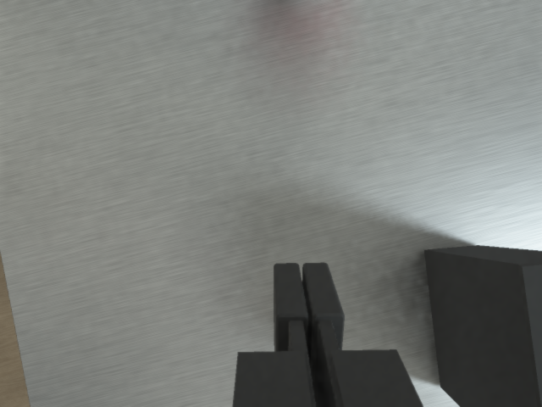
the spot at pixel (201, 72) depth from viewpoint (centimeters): 21.3
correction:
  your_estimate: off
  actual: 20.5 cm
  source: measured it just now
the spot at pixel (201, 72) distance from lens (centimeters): 20.5
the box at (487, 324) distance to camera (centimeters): 13.8
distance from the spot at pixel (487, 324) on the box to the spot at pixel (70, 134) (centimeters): 22.8
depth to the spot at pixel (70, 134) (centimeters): 20.5
